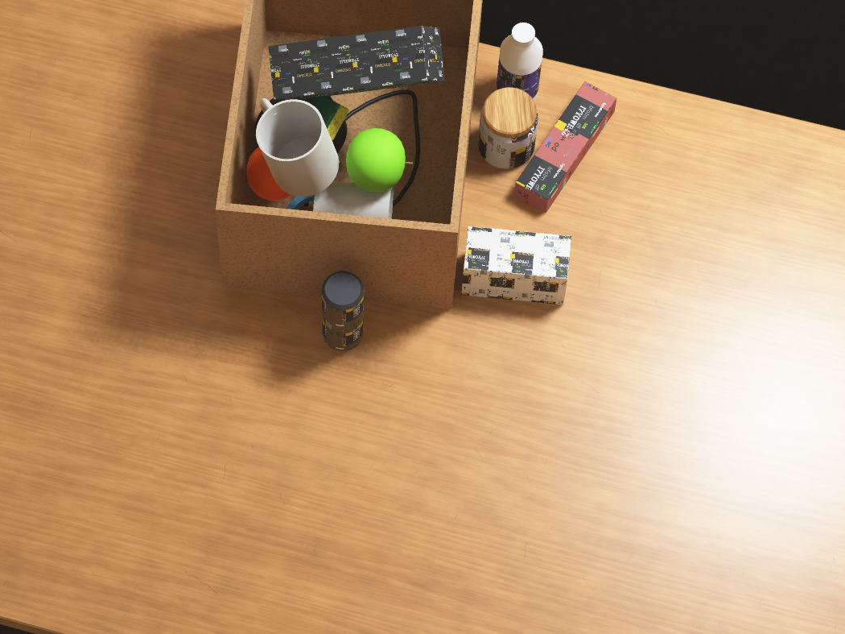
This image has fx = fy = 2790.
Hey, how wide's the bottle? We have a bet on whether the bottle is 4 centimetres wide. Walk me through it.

Depth ≈ 365.4 cm
Opposite edges: (499, 57), (541, 63)
Span in the image = √((541 − 499)² + (63 − 57)²) = 42 px
Actual span = depth × span in the image ÷ focal length = 365.4 × 42 ÷ 2790 = 5.5 cm
